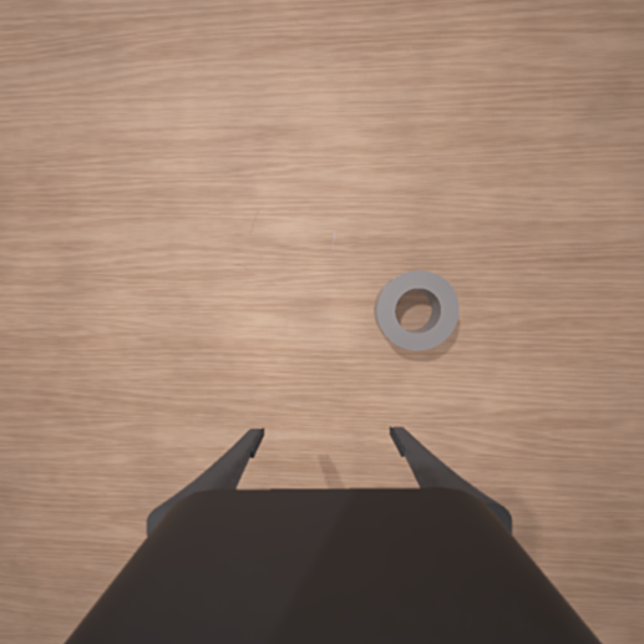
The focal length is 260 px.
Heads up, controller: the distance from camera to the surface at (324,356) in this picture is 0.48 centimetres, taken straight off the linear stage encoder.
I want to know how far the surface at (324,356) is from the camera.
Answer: Roughly 21 centimetres. The 0.48 centimetres figure must have the wrong number or unit.
